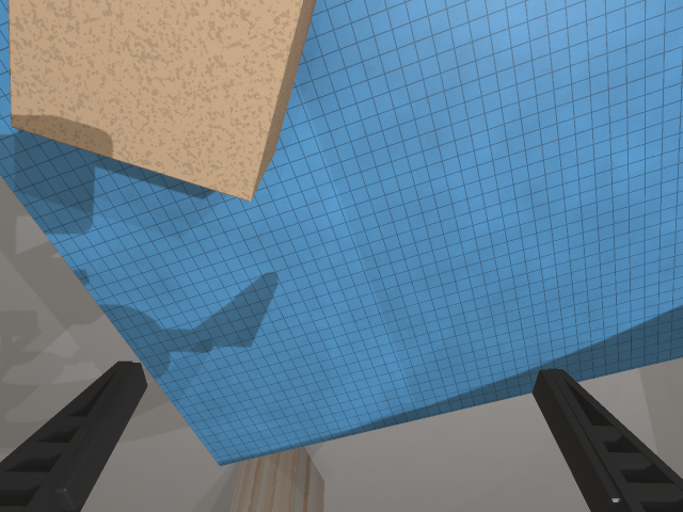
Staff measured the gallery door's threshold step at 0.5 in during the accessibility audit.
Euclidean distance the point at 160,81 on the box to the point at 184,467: 66.8 in
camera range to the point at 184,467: 61.4 in
